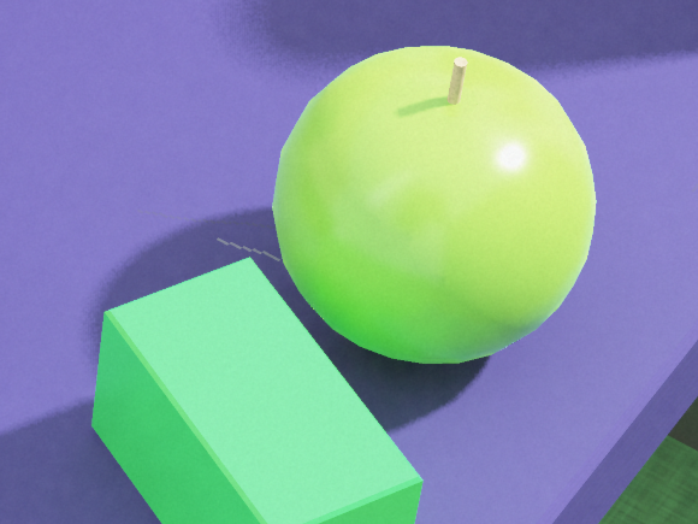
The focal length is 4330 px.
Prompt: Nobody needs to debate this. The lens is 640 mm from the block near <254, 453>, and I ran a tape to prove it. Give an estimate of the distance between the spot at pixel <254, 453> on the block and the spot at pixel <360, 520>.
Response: approx. 18 mm

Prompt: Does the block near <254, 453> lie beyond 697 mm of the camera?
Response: no

